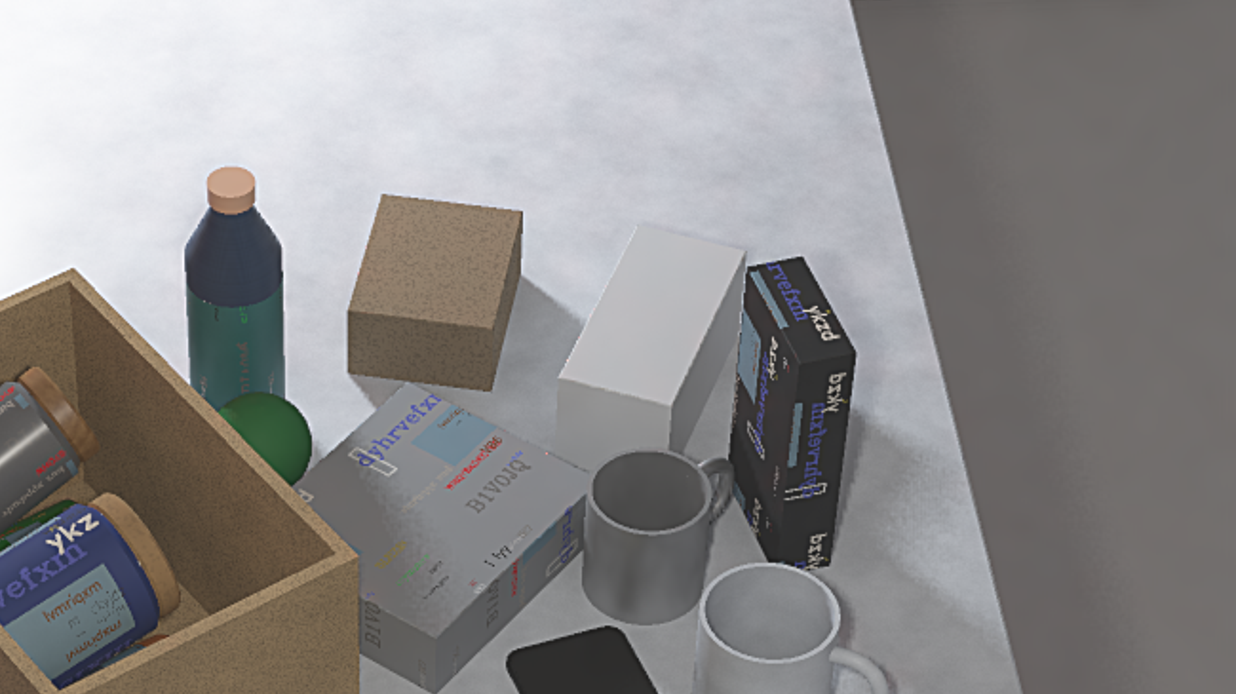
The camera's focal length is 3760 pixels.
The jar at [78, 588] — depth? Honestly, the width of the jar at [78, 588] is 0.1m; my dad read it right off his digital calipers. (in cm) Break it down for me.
Real size: about 10.0 cm (given)
Edge pixels: (10, 634), (155, 540)
Size in the image = sqrt((155 - 10)^2 + (634 - 540)^2) = 173 px
Distance = focal length * real size / size in the image = 3760 * 10.0 / 173 = 217.3 cm
